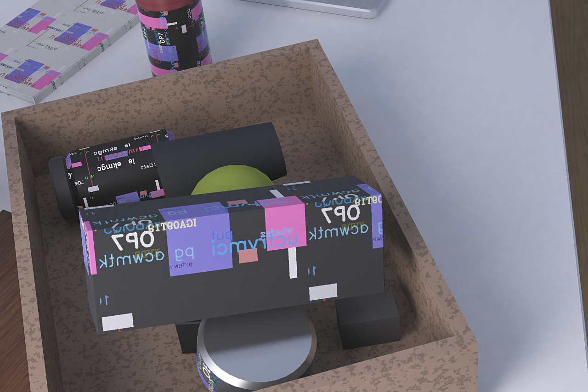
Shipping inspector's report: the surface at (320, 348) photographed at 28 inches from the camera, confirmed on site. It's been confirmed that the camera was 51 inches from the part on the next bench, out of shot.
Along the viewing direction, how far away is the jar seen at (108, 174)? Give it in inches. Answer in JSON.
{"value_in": 31.4}
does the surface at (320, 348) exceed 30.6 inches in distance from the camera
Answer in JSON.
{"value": false}
